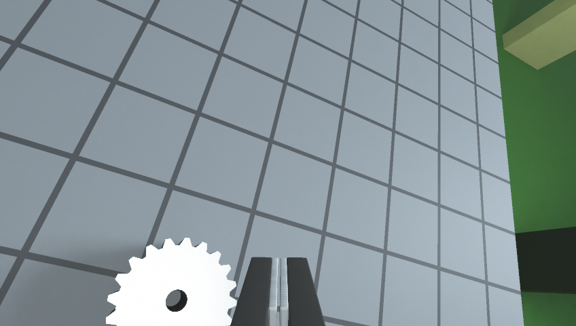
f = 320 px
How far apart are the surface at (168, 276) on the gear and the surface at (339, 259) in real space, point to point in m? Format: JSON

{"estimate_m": 0.083}

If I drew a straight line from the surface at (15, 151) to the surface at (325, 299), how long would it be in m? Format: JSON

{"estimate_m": 0.138}

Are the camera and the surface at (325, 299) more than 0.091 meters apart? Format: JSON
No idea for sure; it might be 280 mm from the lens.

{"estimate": true}

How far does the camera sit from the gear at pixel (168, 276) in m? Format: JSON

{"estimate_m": 0.103}

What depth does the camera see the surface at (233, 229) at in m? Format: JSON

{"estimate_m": 0.138}

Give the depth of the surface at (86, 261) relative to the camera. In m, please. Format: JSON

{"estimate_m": 0.114}

